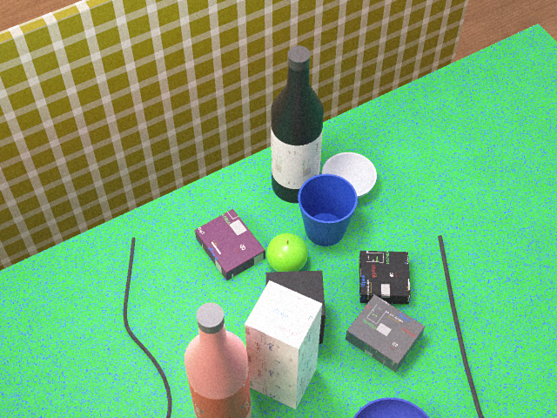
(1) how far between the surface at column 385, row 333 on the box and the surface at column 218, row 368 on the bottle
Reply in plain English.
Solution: Estimated: 31.6 centimetres.
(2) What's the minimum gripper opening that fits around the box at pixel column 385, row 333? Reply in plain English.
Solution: Maybe 8.8 centimetres.
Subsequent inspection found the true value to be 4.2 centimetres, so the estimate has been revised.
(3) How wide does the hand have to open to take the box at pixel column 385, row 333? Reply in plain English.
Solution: 4.2 centimetres wide.
